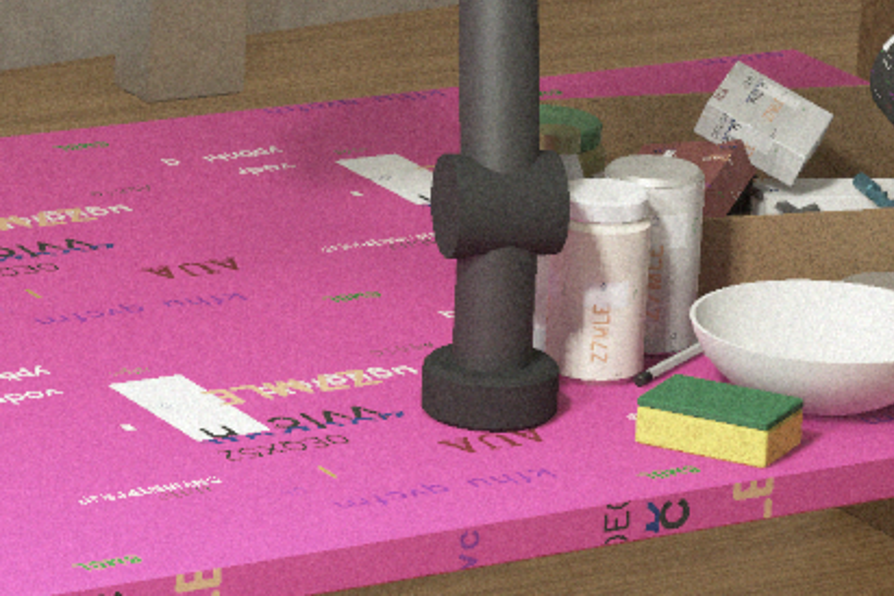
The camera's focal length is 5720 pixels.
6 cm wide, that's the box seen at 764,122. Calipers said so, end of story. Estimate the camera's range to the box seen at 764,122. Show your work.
True span = 6.0 cm (from the question)
Endpoints: (714, 95), (812, 151)
Span in the image = √((812 - 714)² + (151 - 95)²) = 113 px
Depth = focal length × true span / span in the image = 5720 × 6.0 / 113 = 303.7 cm
